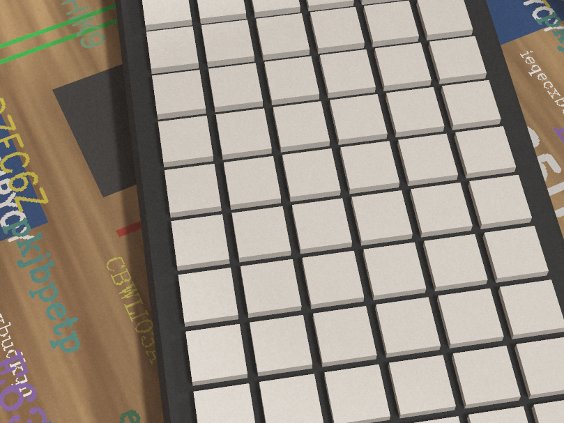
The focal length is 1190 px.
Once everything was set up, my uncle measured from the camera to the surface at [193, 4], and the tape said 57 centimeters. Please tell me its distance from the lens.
57 centimeters.
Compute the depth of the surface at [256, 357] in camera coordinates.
About 47.2 centimeters.
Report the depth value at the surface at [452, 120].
About 53.2 centimeters.
